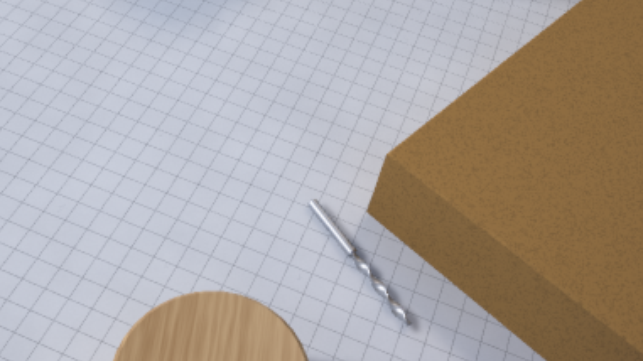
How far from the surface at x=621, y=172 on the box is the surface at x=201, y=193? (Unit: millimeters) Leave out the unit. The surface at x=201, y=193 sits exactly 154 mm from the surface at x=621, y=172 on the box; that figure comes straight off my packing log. 154
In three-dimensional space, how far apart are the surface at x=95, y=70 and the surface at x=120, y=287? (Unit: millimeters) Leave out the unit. 109
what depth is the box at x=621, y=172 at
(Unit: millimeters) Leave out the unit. 263
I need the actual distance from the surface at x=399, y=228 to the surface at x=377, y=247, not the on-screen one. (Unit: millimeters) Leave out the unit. 11
